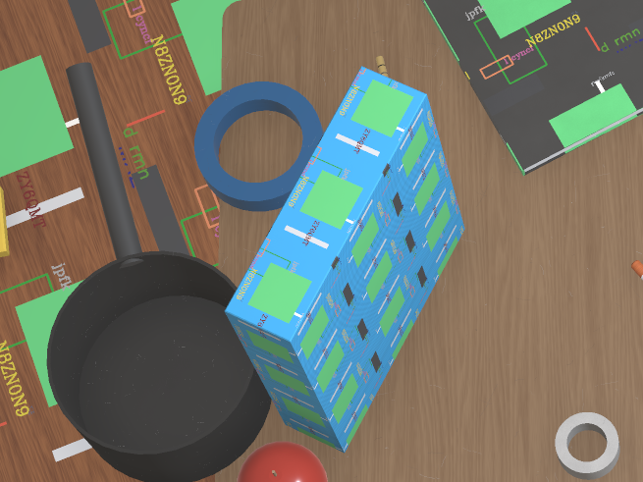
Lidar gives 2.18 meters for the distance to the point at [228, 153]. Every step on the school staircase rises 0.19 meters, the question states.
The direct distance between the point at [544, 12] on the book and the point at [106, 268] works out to 0.39 meters.
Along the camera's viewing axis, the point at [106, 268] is 2.07 meters out.
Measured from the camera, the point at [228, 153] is 2.18 meters away.
